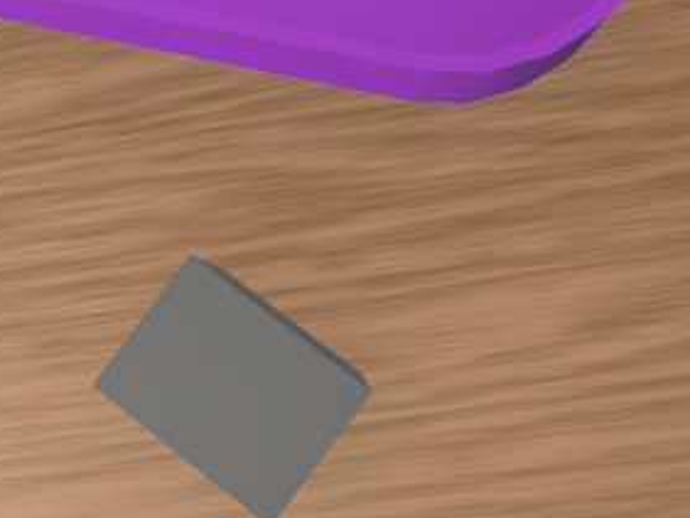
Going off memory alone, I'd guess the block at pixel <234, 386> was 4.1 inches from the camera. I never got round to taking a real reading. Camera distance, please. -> about 5 inches
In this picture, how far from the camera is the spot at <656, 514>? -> about 6.6 inches
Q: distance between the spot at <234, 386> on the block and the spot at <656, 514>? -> about 3.8 inches
